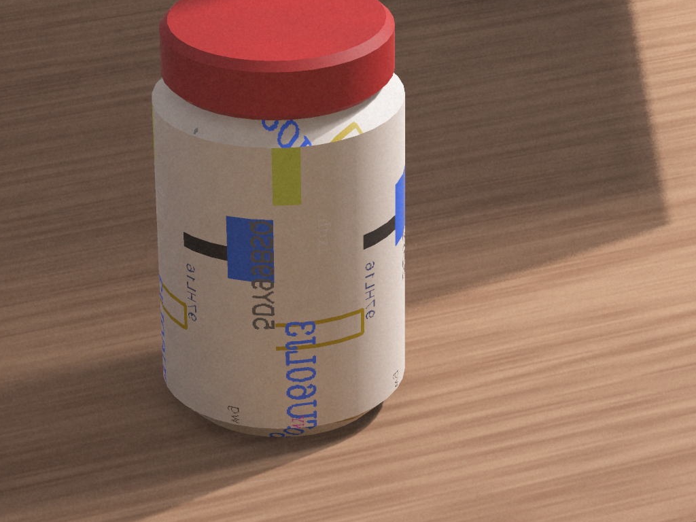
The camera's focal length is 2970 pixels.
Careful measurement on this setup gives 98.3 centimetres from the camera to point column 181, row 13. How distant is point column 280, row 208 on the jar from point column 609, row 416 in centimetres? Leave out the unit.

14.6

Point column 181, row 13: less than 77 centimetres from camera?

No

